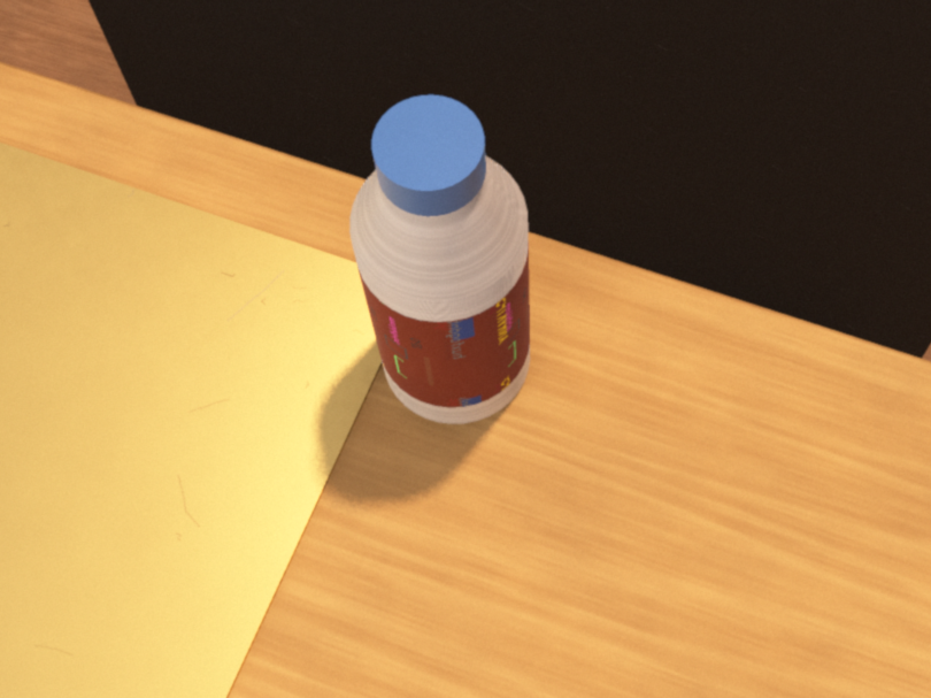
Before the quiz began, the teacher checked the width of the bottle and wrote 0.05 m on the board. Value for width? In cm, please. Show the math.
Real span = 5.0 cm, as given
No estimate is needed, so the answer is 5.0 cm.
